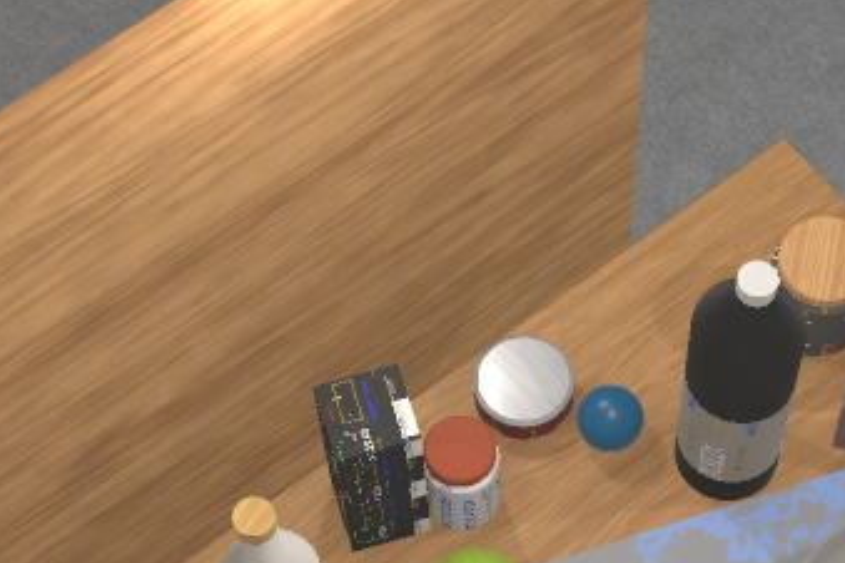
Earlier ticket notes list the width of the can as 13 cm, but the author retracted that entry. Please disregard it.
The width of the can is 8 cm.
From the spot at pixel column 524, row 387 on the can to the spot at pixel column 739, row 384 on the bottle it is 26 cm.
